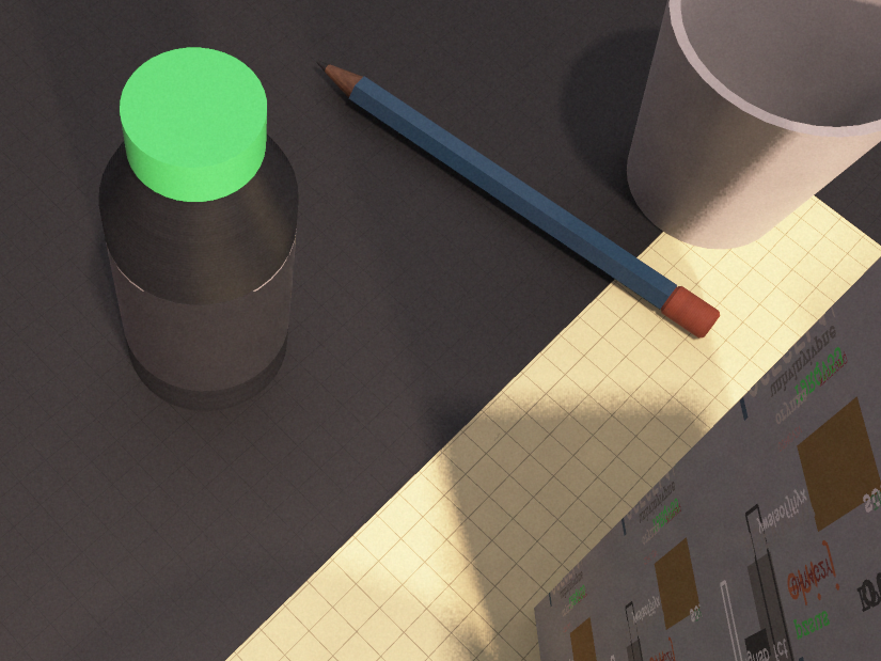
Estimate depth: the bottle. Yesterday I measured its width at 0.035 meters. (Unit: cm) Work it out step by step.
Real size ~ 3.5 cm (from the question)
Opposite edges: (102, 223), (295, 235)
Apparent size = sqrt((295 - 102)**2 + (235 - 223)**2) = 193 px
Focal length ~ 1180 px
Depth = focal length * real size / apparent size = 1180 * 3.5 / 193 = 21.4 cm
